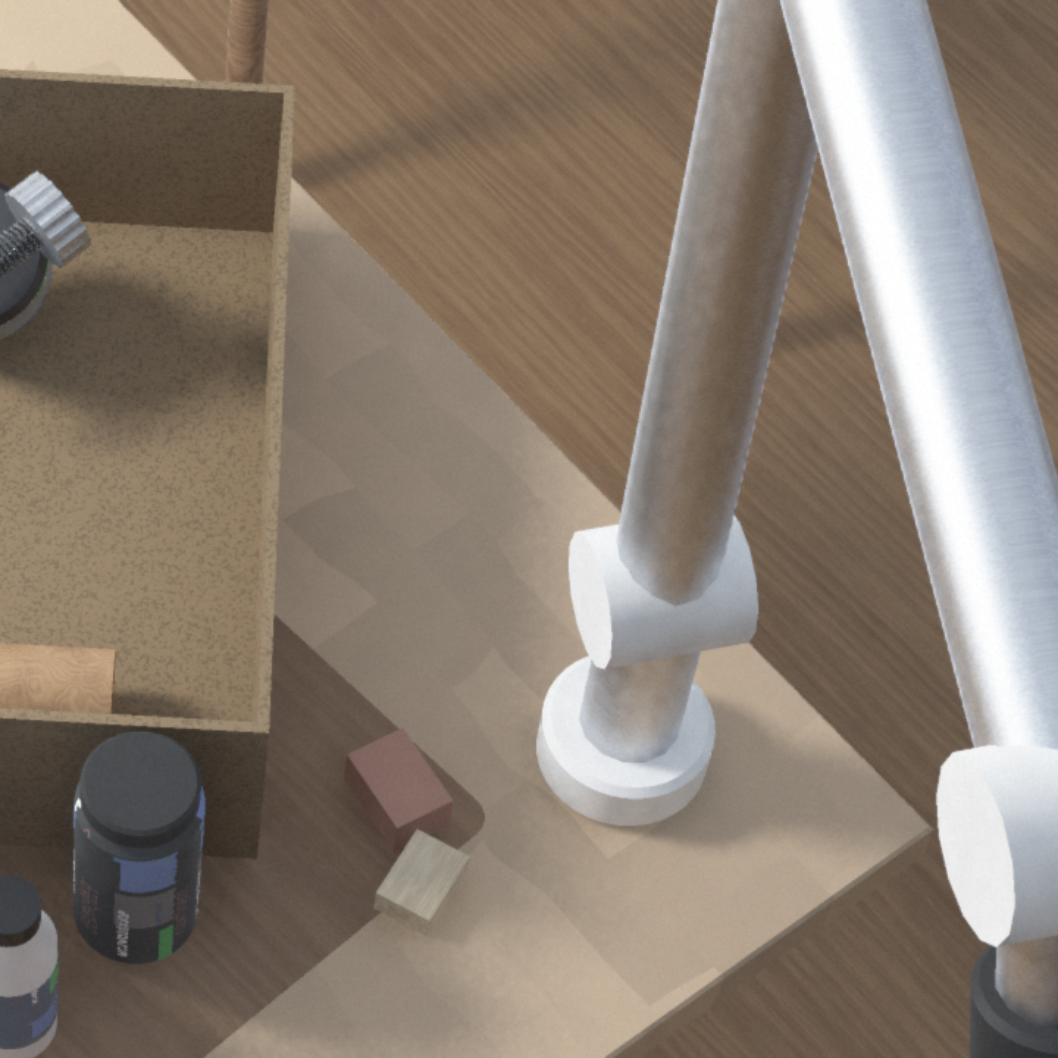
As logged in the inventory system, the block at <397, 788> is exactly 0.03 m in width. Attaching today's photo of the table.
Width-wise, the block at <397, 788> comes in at 0.03 m.
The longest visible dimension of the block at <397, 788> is 0.04 m.
